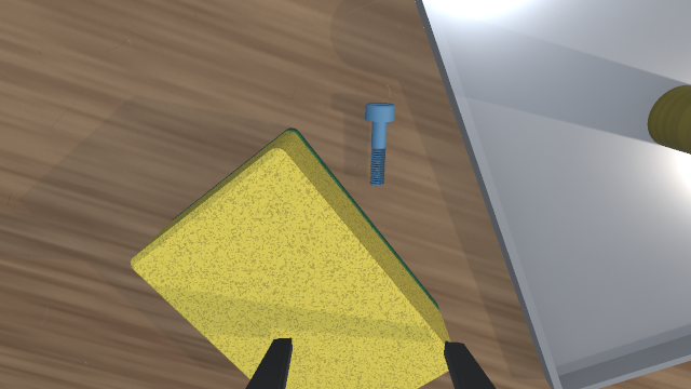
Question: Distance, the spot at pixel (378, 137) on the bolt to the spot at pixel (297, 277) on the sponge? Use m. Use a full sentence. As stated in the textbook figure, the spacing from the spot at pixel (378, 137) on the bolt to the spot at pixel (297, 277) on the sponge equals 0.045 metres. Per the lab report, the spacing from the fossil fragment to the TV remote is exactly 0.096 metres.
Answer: Measured in 3D, the distance from the spot at pixel (378, 137) on the bolt to the spot at pixel (297, 277) on the sponge is 0.045 metres.

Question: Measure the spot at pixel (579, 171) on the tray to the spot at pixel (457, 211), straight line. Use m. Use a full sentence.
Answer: Taking depth into account, the spot at pixel (579, 171) on the tray and the spot at pixel (457, 211) are 0.038 metres apart.

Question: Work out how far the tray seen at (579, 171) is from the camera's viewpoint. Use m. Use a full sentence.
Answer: The camera is separated from the tray seen at (579, 171) by 0.122 metres.

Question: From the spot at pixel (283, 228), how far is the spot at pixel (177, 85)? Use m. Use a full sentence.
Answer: The straight-line distance between the spot at pixel (283, 228) and the spot at pixel (177, 85) is 0.055 metres.

